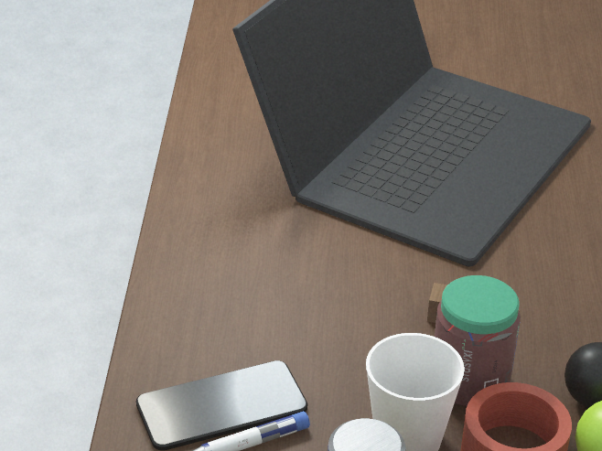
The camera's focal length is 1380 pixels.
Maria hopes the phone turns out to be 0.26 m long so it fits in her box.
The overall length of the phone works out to 0.16 m.
